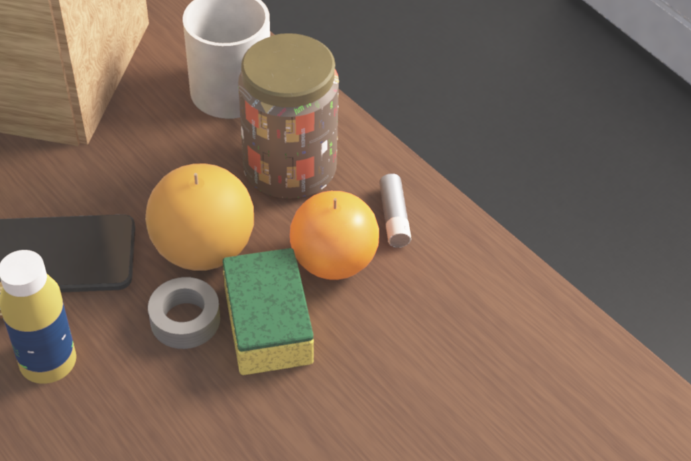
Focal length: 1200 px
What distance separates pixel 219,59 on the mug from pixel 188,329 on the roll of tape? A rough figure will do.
0.25 metres
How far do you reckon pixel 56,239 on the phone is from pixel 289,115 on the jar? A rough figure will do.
0.21 metres
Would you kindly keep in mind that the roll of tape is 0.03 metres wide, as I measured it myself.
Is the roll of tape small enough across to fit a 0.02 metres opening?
nope
